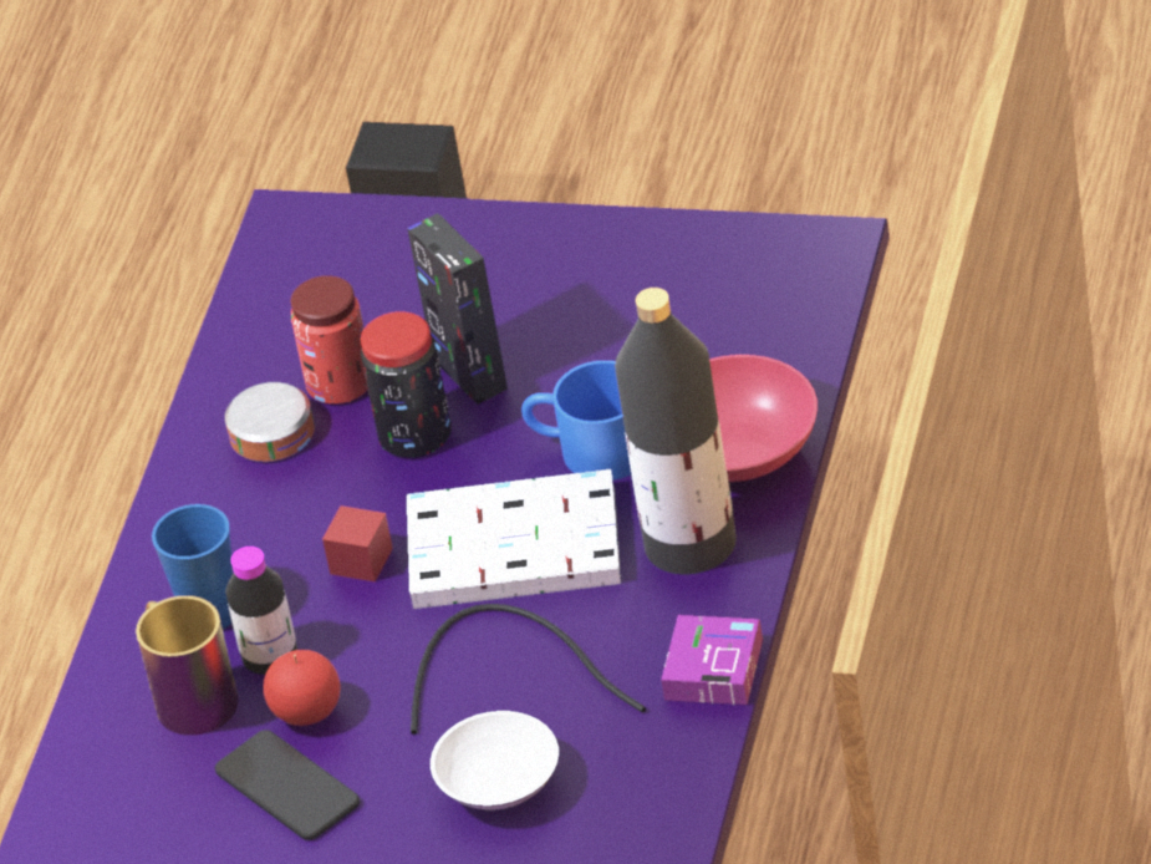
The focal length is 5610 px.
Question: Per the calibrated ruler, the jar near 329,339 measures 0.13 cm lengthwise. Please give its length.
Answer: That 0.13 cm doesn't fit this picture. I'd estimate 0.13 m.

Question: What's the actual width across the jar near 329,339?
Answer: 0.06 m

